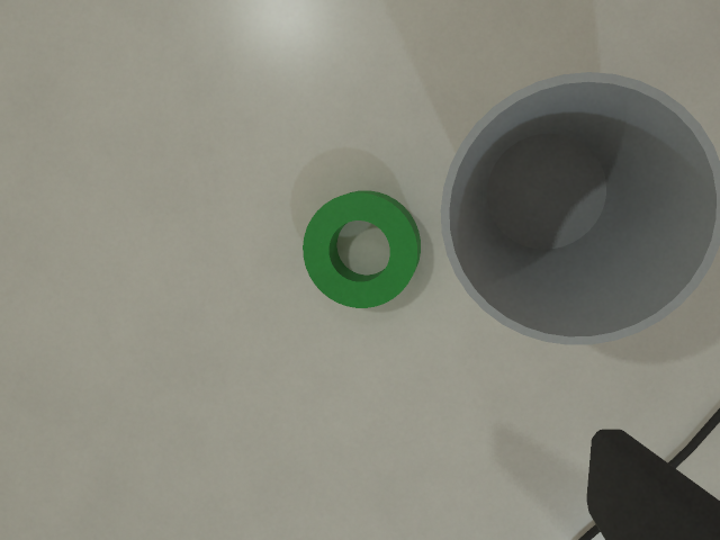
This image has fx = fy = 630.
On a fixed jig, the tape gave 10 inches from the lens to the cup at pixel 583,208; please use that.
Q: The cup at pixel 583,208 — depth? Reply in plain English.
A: No need to estimate: it's 10 inches.
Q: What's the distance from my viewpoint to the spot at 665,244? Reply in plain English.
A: The depth is 7 inches.
